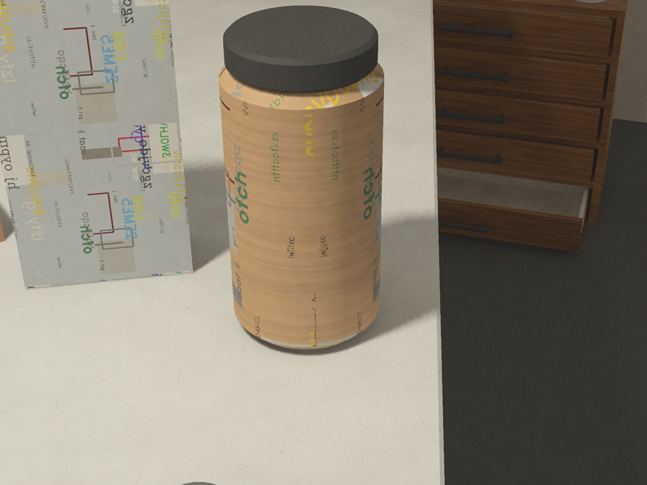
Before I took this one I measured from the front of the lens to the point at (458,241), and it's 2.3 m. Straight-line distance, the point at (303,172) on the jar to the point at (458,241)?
1.869 m
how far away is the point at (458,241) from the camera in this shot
2.3 m
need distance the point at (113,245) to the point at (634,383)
1.518 m
